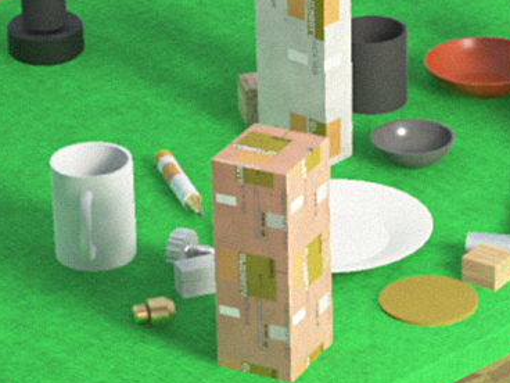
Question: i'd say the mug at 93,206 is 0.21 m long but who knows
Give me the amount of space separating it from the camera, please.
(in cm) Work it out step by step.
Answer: True size ≈ 12.1 cm
Edges: (89, 143), (97, 269)
Apparent size = √((97 - 89)² + (269 - 143)²) = 126 px
Focal length ≈ 3150 px
Distance from the camera = focal length × true size / apparent size = 3150 × 12.1 / 126 = 302.5 cm
